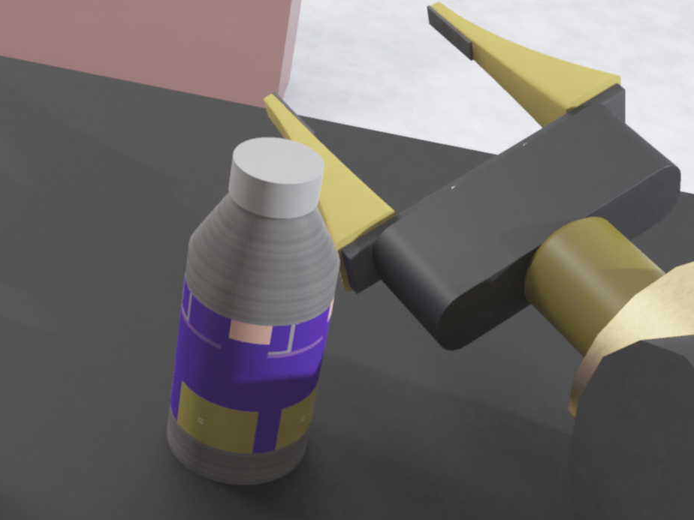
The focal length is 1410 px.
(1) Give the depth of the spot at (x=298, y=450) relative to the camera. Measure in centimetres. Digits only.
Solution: 51.1
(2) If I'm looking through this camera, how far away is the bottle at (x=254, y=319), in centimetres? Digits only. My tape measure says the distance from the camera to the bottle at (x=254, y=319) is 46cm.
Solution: 46
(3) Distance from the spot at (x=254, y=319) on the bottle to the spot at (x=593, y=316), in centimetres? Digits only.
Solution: 11.8
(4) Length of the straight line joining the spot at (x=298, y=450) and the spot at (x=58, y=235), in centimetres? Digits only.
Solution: 17
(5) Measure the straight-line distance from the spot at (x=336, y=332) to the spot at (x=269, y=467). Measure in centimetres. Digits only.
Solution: 10
